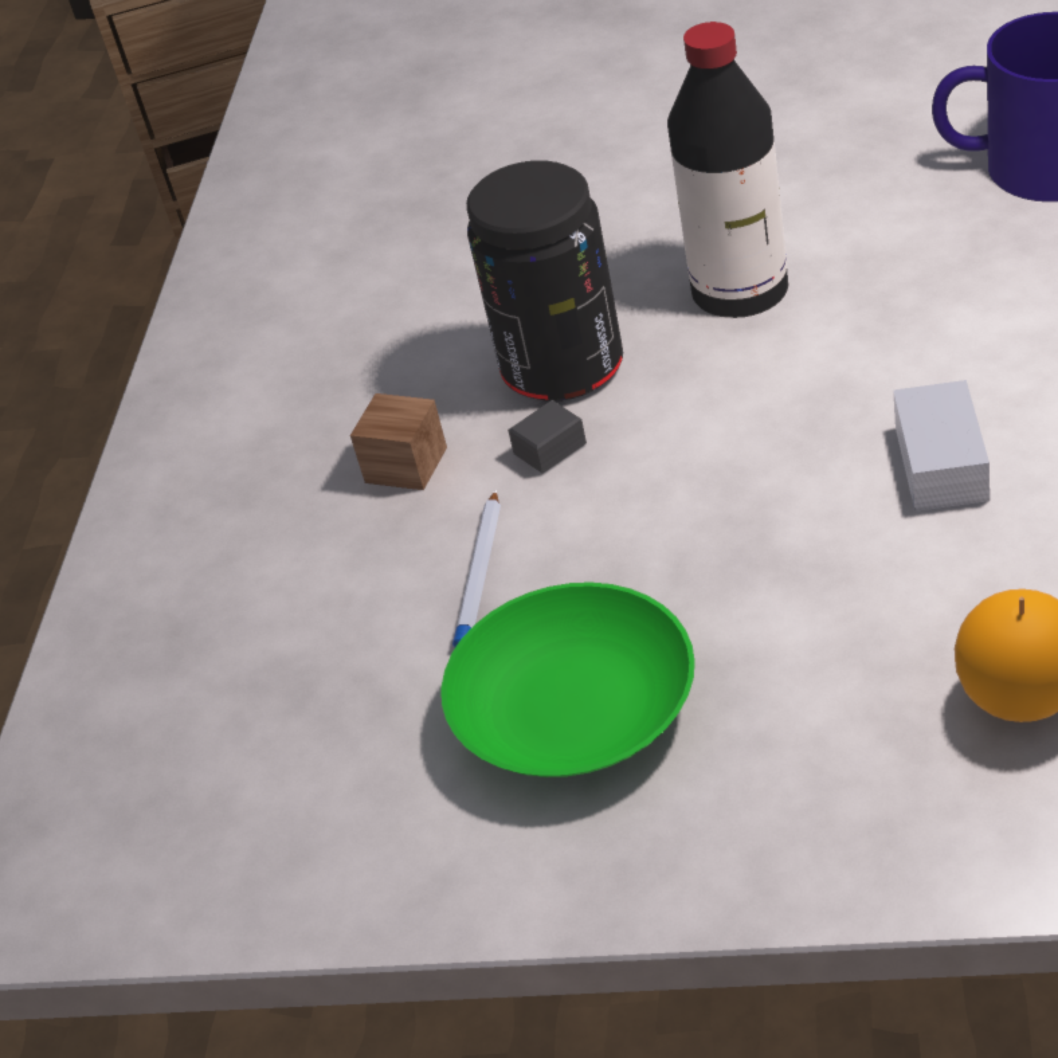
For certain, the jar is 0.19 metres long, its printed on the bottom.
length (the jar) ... 0.19 metres
